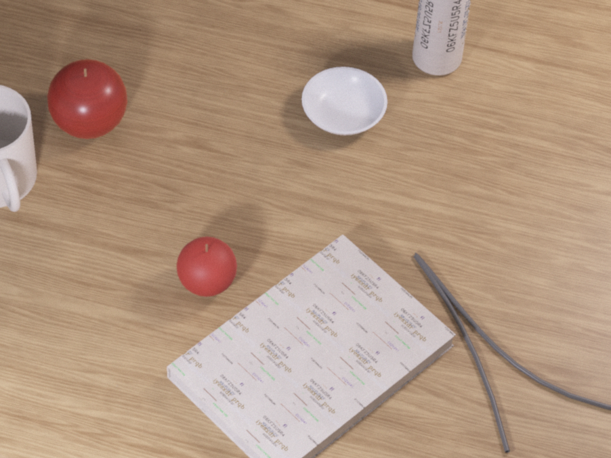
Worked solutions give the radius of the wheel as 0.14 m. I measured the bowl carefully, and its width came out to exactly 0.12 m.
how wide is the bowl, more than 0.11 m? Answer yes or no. yes
